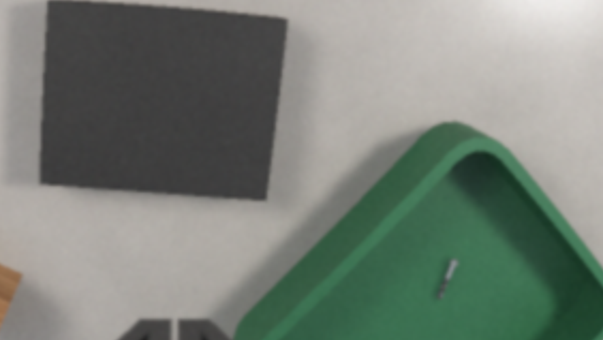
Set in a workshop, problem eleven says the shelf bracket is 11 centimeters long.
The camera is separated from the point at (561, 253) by 43.6 centimeters.
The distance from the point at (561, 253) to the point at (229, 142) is 22.9 centimeters.
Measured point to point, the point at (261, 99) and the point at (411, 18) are 9.7 centimeters apart.
